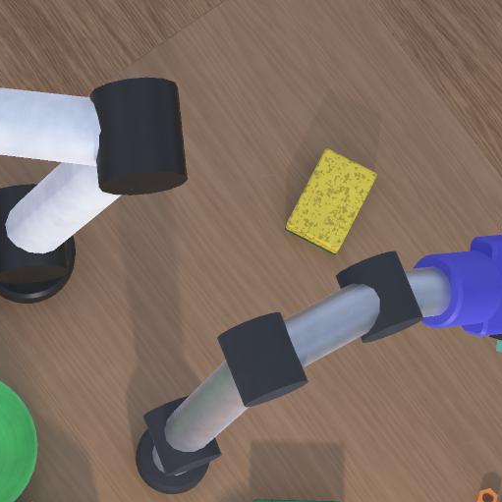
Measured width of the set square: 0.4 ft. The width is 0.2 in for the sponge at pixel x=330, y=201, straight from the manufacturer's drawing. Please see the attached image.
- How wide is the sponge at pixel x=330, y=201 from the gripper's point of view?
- I think there's been a mix-up: it looks like 0.2 ft, not 0.2 in.
